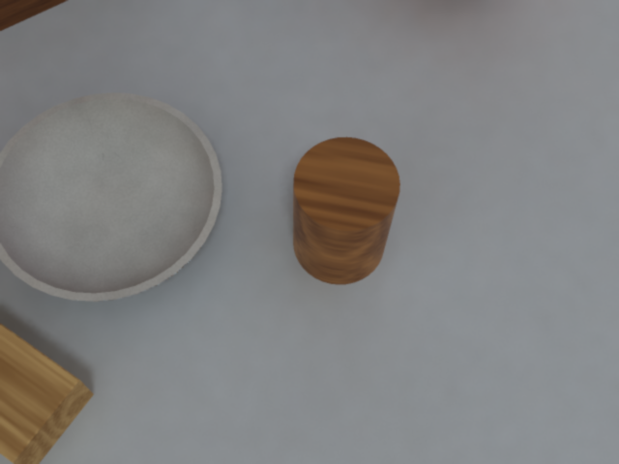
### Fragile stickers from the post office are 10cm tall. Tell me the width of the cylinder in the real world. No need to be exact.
3cm

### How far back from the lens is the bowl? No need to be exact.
31cm

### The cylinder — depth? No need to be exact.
26cm

